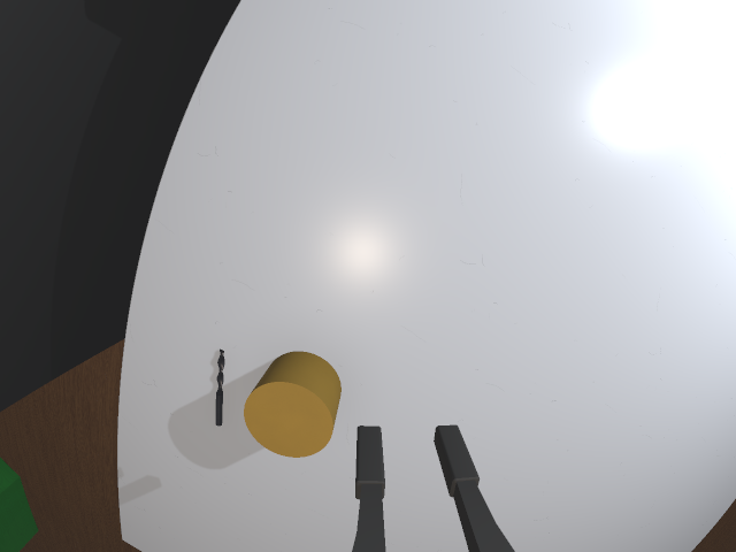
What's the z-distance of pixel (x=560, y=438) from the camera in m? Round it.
0.27 m
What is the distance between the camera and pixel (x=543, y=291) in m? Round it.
0.24 m
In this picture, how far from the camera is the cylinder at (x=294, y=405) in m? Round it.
0.21 m
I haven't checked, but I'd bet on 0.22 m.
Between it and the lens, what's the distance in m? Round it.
0.21 m
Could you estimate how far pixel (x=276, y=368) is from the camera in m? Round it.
0.23 m
